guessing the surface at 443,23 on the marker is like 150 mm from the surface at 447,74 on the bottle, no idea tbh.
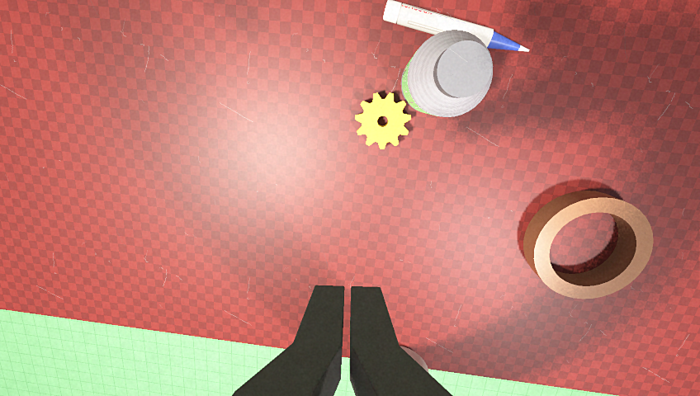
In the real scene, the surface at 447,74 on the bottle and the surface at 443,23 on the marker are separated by 117 mm, point to point.
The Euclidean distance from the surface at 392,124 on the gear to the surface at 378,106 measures 21 mm.
